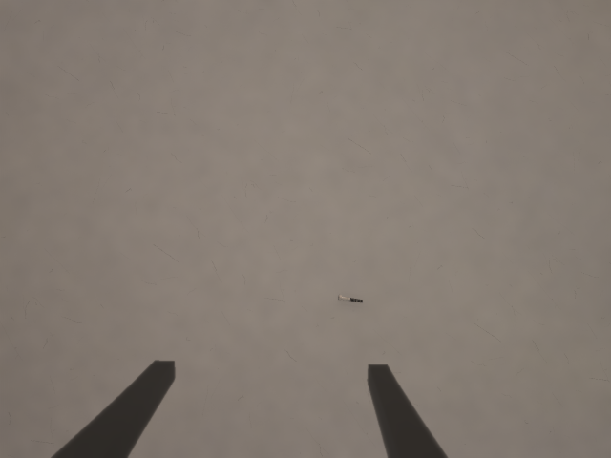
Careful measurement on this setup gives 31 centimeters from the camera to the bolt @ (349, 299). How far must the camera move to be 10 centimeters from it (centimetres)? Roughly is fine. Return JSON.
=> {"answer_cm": 21}
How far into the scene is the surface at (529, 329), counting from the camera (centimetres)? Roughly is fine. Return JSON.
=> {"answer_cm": 32}
